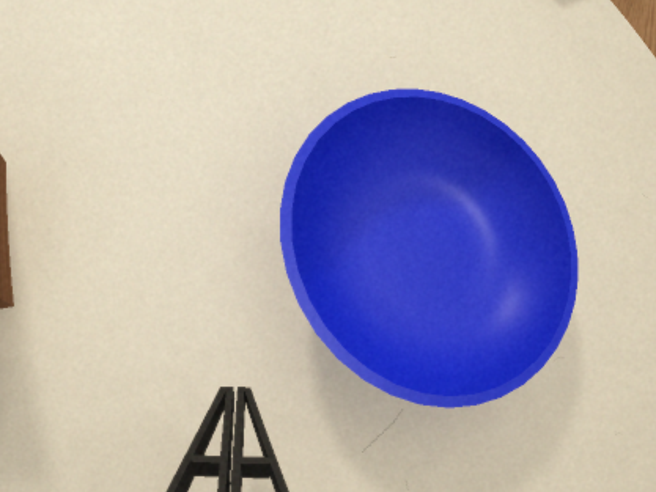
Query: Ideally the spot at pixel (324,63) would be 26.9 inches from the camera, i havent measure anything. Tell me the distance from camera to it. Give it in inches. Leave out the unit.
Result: 7
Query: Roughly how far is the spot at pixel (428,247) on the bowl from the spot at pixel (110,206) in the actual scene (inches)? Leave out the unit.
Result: 3.9
